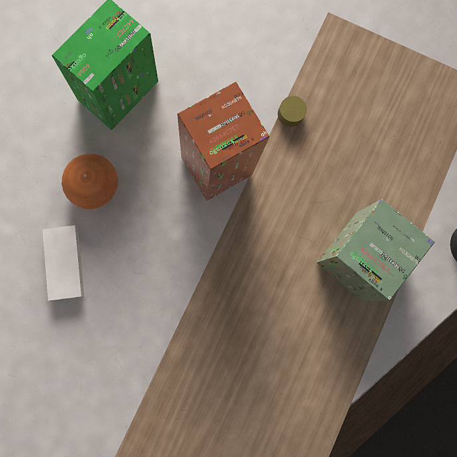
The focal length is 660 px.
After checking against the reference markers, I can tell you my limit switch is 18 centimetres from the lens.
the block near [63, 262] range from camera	79 centimetres
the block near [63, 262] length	8.4 centimetres
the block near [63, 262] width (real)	4.3 centimetres
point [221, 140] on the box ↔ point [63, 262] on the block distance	27.9 centimetres
